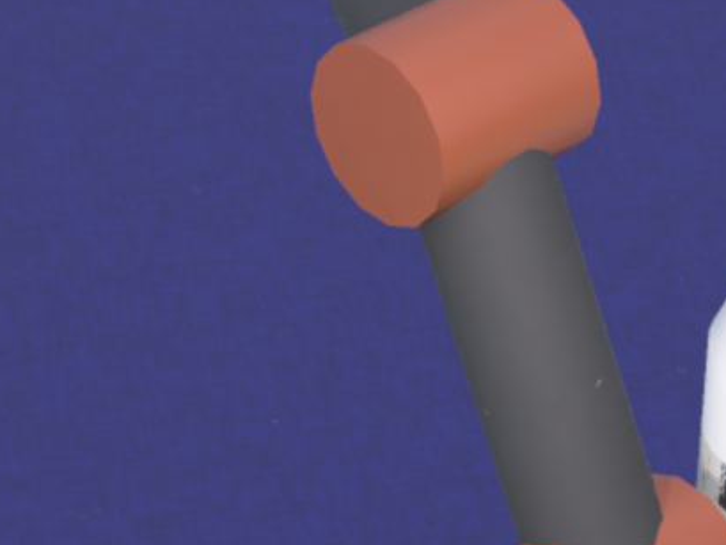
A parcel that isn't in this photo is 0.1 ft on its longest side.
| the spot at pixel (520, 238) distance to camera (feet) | 4.3 |
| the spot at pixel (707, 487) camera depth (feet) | 4.6 |
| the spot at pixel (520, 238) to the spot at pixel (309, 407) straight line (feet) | 4.9 |
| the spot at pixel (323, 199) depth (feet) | 9.9 |
